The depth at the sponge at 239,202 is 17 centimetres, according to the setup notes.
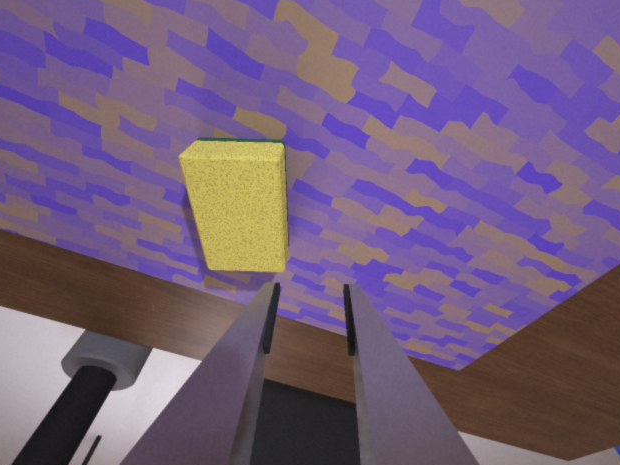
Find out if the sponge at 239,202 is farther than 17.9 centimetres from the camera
no
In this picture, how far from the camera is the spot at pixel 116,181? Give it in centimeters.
20 centimetres
